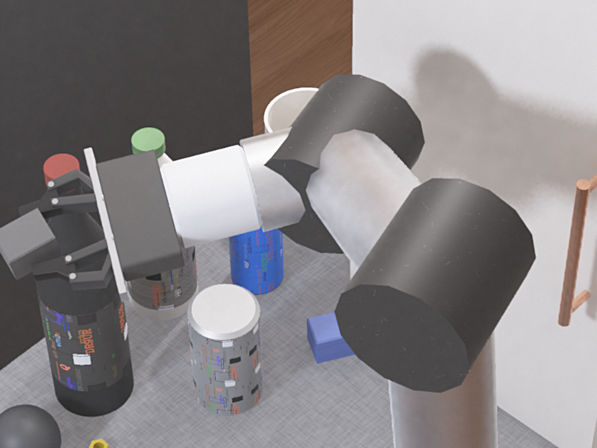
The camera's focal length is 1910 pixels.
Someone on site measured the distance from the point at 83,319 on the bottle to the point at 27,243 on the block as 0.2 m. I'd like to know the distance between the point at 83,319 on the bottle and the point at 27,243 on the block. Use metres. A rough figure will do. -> 0.2 m
